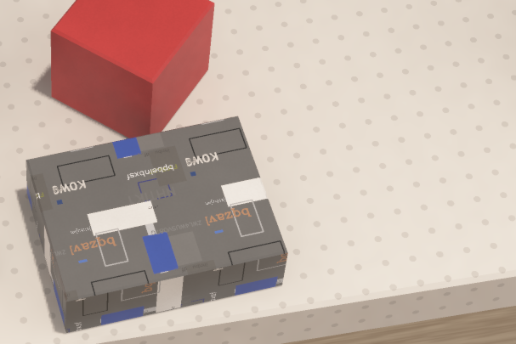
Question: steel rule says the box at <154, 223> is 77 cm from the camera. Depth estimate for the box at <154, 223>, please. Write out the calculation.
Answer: Depth ≈ 77.0 cm (from the question)
There's nothing to calculate: the depth is 77.0 cm.
